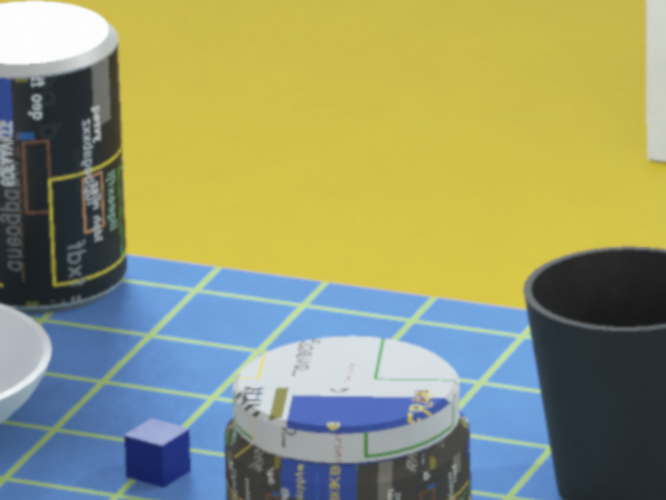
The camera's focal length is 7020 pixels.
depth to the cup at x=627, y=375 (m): 2.63
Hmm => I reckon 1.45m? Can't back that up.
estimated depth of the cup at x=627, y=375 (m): 2.63
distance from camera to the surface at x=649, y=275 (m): 2.69
